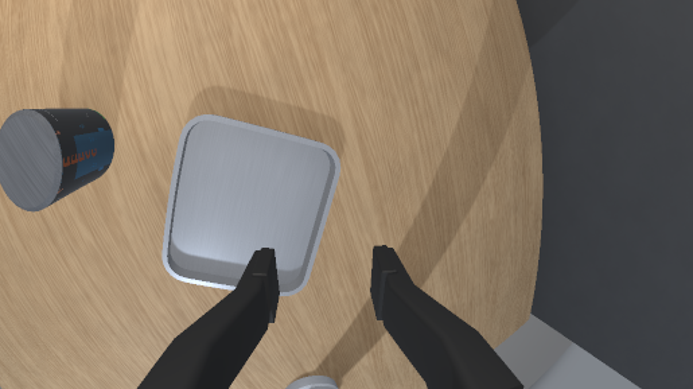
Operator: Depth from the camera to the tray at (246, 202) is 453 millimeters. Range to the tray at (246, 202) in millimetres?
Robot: 453 millimeters.
